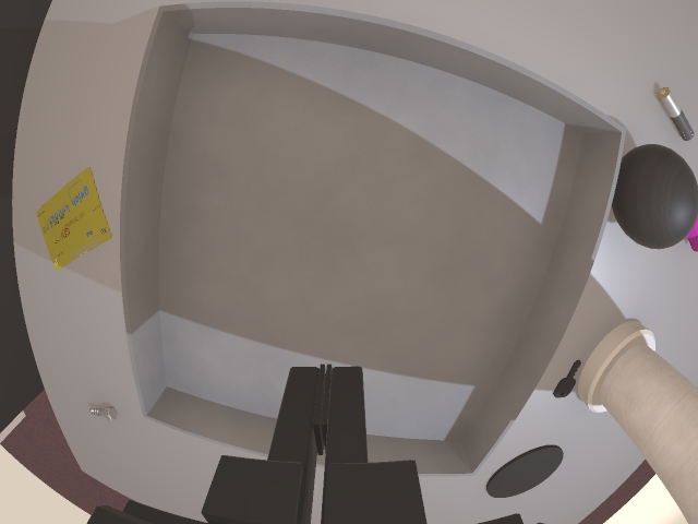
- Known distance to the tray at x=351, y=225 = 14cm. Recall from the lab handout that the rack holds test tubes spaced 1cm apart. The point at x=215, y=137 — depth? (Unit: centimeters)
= 12.7
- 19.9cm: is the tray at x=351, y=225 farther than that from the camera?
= no
